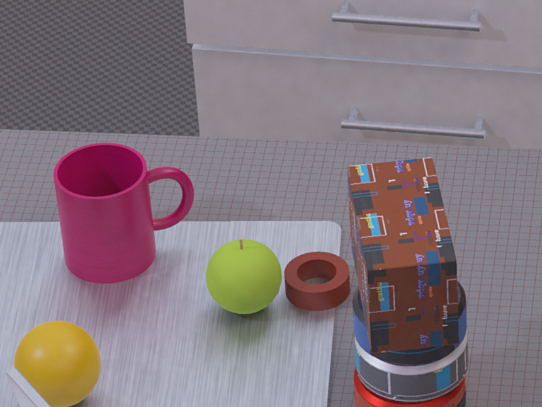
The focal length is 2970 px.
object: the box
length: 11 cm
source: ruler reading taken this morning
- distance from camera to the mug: 178 cm
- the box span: 11 cm
